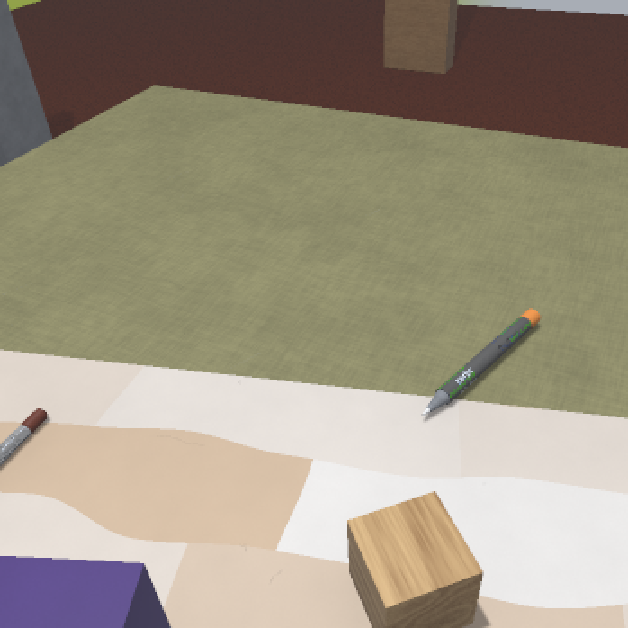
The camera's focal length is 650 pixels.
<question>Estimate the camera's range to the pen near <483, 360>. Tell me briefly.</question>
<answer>Depth: 34.4 centimetres.</answer>
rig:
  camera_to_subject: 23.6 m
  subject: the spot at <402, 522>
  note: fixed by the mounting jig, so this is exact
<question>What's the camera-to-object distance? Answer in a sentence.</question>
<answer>About 23.6 centimetres, going by the photo. Is 23.6 m a typo?</answer>
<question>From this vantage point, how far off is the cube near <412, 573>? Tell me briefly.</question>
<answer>22 centimetres.</answer>
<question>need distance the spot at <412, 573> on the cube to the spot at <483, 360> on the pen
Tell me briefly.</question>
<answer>Looks like 15 centimetres.</answer>
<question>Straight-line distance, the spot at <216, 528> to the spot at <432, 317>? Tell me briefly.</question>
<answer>About 18.4 centimetres, straight-line.</answer>
